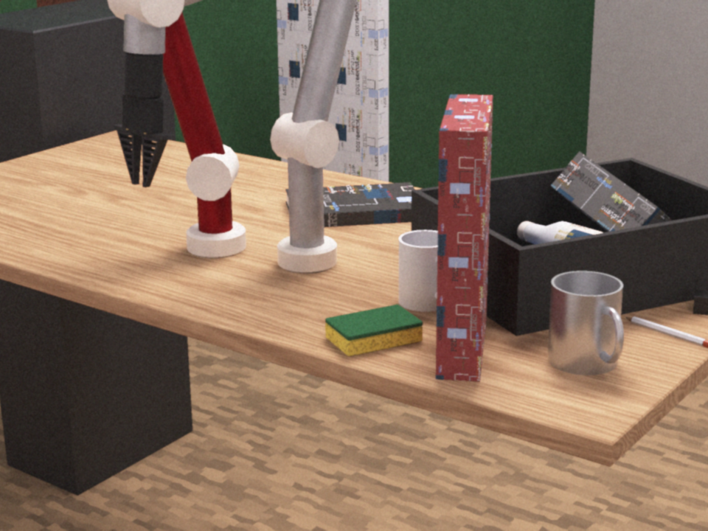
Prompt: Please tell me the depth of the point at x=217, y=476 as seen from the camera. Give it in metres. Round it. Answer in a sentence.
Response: The depth is 3 metres.

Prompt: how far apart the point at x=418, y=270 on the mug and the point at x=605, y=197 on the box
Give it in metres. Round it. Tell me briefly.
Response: Somewhere around 0.3 metres.

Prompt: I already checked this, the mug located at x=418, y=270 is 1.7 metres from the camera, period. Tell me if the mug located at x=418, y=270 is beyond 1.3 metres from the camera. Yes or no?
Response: Yes.

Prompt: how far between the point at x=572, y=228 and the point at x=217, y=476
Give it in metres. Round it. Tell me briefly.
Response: Straight line: 1.5 metres.

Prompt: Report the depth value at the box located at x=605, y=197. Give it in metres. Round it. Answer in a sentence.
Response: That's 1.8 metres.

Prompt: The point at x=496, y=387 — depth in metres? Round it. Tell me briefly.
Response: Depth: 1.5 metres.

